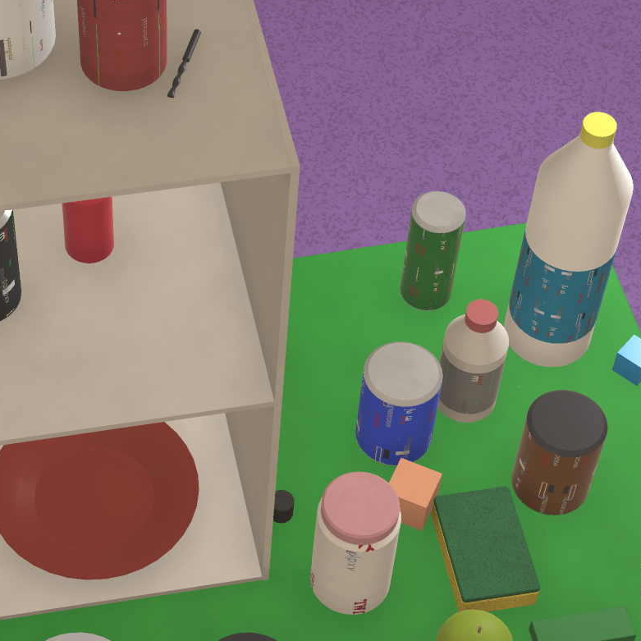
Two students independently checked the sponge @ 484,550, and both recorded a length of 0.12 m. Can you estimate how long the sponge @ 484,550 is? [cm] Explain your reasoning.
Physical size = 12.0 cm (given)
No estimate is needed, so the answer is 12.0 cm.
